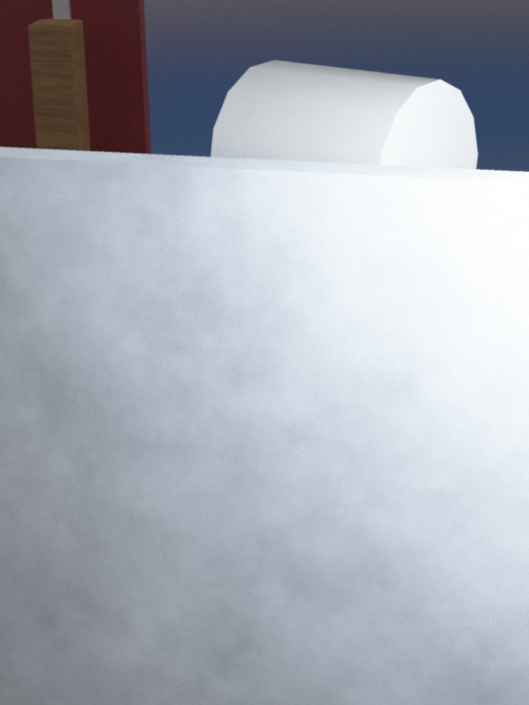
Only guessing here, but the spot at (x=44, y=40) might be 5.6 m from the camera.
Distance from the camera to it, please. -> The spot at (x=44, y=40) sits about 4.102 m away.
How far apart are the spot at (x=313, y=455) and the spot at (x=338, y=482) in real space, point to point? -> About 0.019 m apart.
